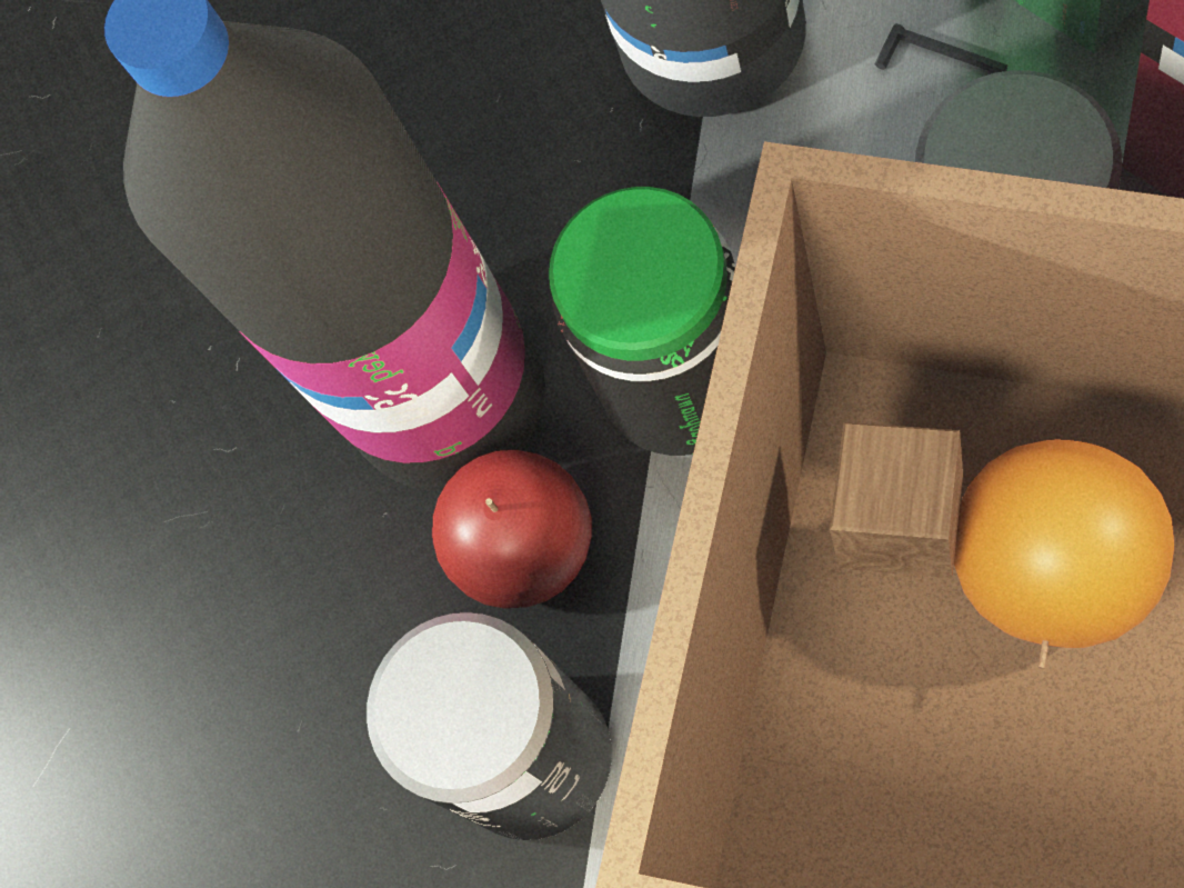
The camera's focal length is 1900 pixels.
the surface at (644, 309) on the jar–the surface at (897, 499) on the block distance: 0.11 m
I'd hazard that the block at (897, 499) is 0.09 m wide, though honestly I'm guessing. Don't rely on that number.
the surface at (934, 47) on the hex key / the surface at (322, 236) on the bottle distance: 0.35 m
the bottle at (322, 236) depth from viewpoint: 0.59 m
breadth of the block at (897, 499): 0.04 m
